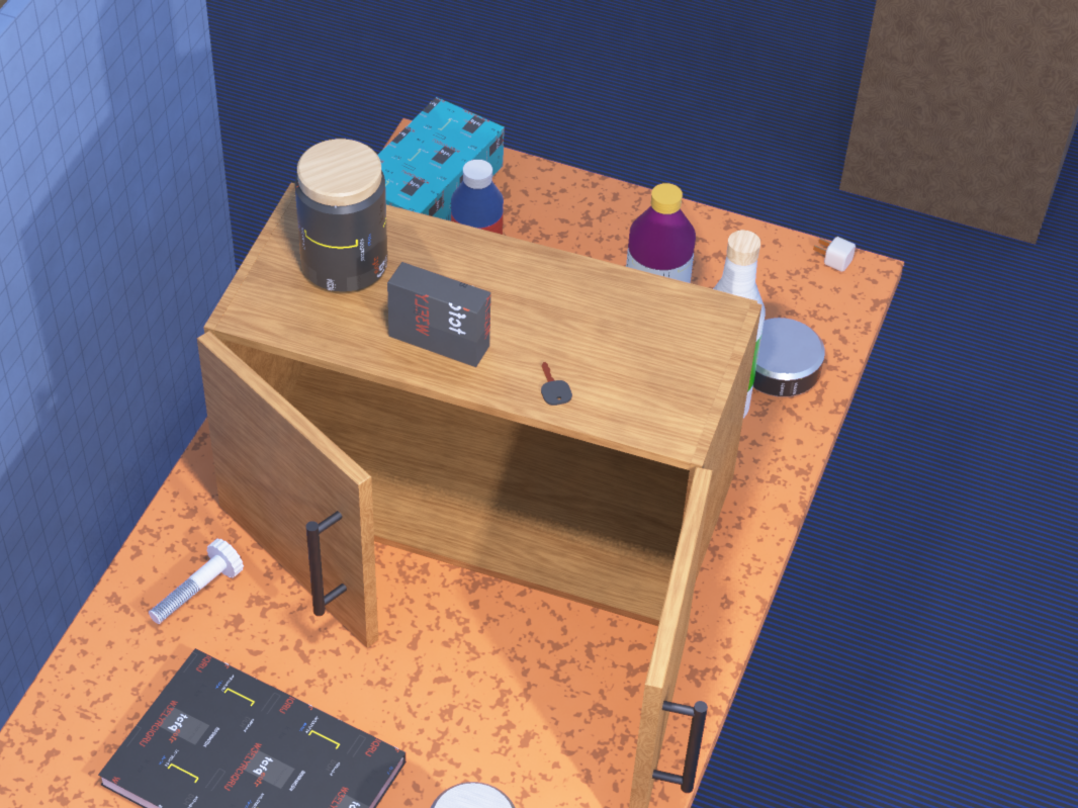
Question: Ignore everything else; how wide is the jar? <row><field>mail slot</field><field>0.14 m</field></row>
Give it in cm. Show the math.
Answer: Distance ~ 181.3 cm
Endpoints: (297, 216), (385, 213)
Size in the image = sqrt((385 - 297)**2 + (216 - 213)**2) = 88 px
Focal length ~ 2070 px
Real size = distance * size in the image / focal length = 181.3 * 88 / 2070 = 7.7 cm
